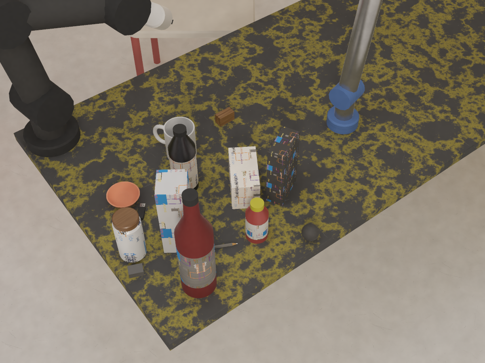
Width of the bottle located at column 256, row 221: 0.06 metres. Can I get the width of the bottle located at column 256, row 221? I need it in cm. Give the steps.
True size ≈ 6.0 cm (from the question)
There's nothing to calculate: the width is 6.0 cm.
